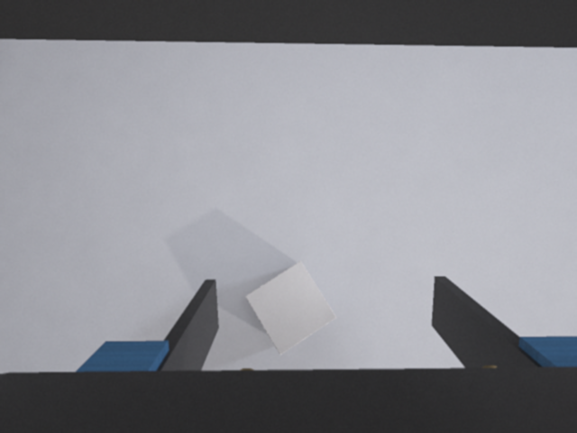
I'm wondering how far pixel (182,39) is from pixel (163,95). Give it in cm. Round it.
About 109 cm
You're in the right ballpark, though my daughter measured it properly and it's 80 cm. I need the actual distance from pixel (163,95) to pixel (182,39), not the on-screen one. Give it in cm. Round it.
80 cm
